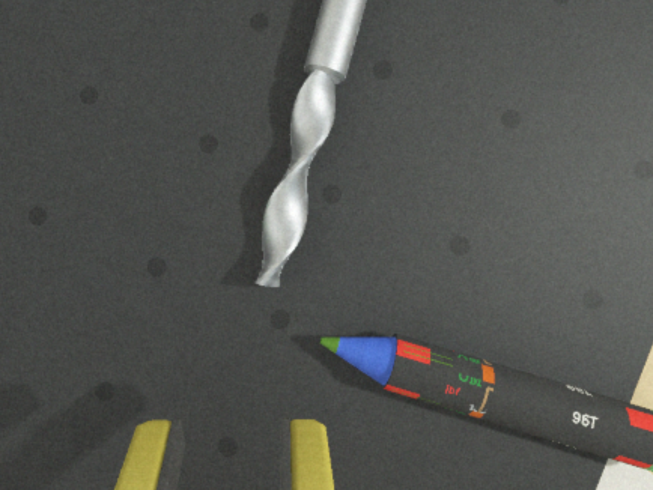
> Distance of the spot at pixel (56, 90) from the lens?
about 14 centimeters
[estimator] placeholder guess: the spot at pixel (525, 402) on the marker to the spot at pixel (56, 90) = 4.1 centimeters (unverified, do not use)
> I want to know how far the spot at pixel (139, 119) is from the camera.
about 14.1 centimeters
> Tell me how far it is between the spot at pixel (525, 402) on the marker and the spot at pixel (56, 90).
about 15.4 centimeters
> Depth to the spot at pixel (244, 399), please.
about 14.4 centimeters
